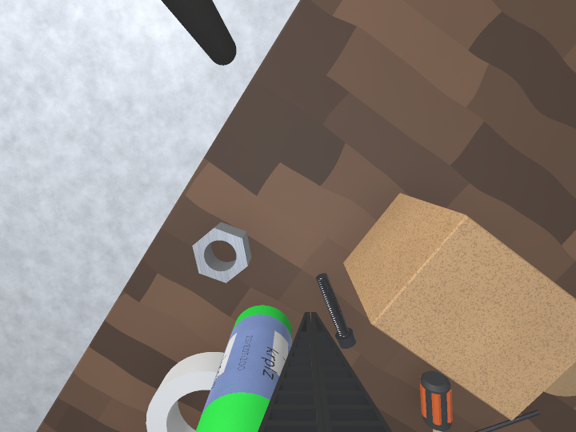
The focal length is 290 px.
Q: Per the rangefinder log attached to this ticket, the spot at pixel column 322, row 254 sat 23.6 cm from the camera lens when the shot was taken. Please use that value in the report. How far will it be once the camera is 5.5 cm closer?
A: Going by the figure you gave, it's 18.1 cm.
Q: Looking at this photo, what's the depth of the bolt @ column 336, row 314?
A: Depth: 23.3 cm.
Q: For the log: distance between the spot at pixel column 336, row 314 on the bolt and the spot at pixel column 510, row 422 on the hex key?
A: 19.7 cm
